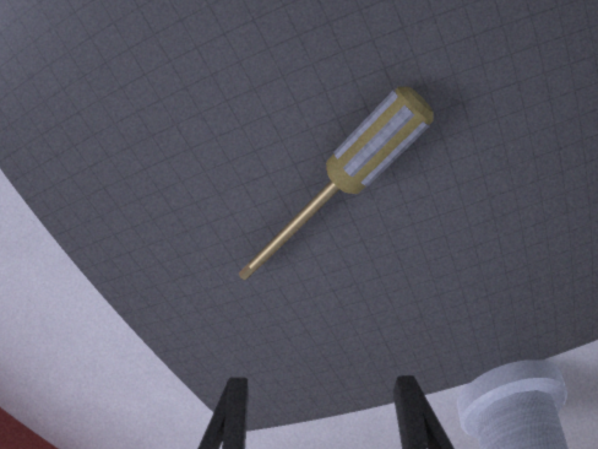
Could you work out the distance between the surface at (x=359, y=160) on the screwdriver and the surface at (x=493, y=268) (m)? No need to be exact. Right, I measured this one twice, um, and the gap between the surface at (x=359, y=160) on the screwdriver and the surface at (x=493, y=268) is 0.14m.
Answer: 0.14m
